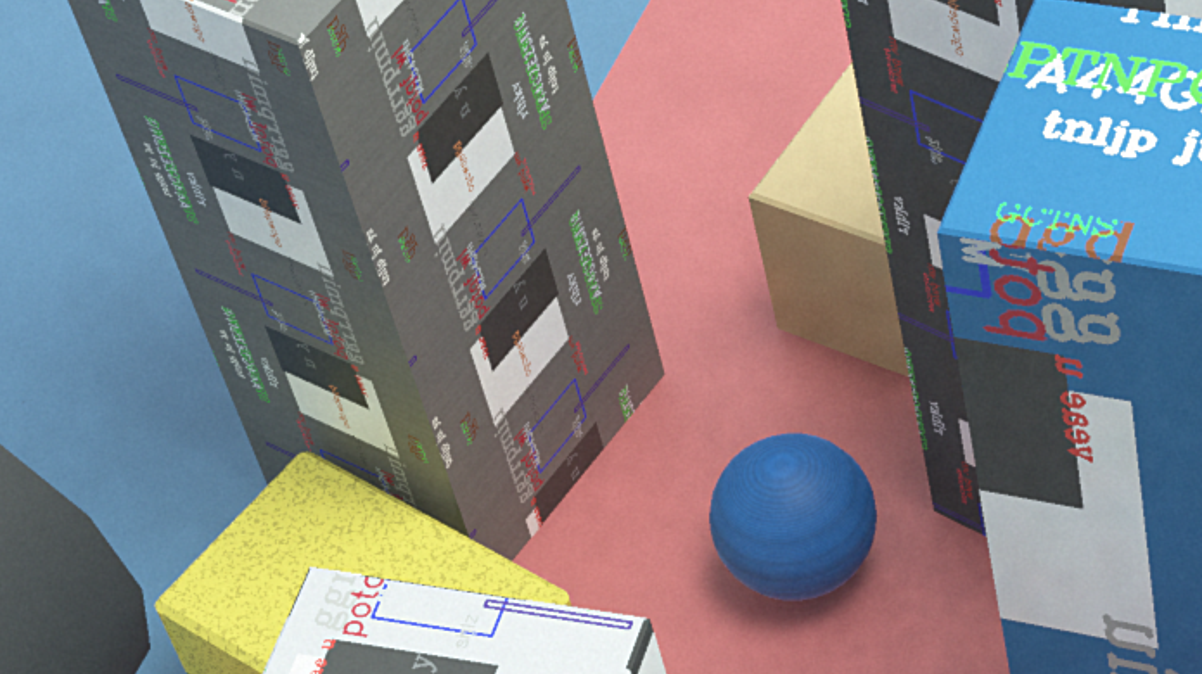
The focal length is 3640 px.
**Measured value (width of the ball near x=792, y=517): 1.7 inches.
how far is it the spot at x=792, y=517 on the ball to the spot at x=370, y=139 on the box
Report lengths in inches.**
6.1

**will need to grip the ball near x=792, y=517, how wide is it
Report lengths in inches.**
1.7

